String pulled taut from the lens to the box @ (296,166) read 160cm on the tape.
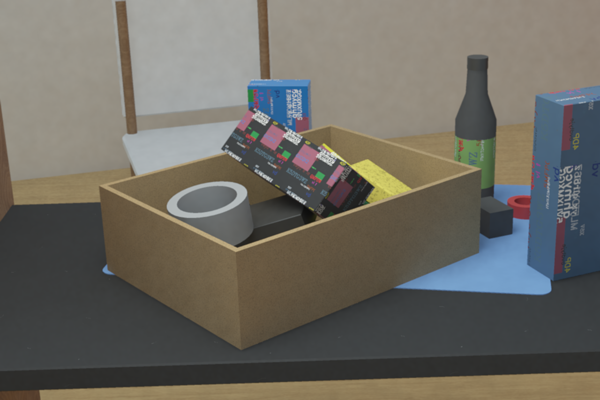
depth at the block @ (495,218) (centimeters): 177
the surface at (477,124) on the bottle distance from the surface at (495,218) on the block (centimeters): 18
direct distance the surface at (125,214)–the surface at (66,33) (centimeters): 325
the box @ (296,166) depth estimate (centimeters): 160
